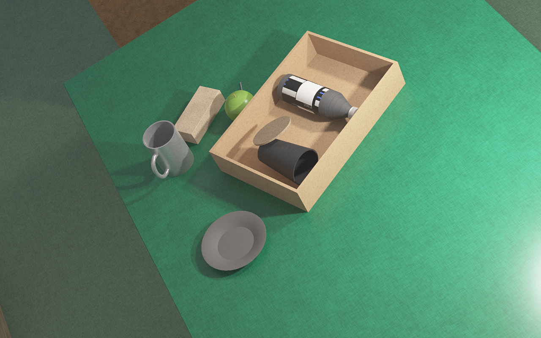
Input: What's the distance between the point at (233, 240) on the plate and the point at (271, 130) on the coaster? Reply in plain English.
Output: I'd say 0.26 m.
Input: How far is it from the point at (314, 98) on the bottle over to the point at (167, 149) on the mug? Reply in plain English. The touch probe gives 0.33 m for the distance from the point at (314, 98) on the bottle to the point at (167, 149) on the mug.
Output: Based on your figure, 0.33 m.
